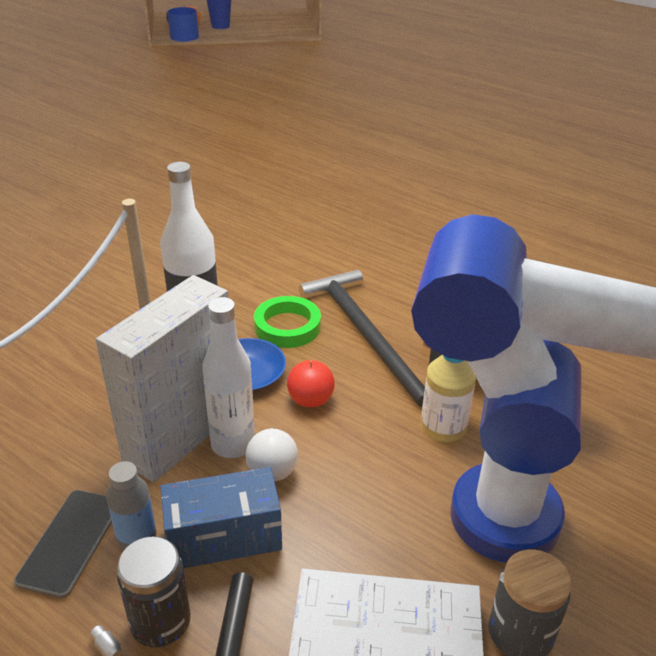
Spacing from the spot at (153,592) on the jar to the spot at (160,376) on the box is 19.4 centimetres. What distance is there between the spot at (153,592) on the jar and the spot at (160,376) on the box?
19.4 centimetres.

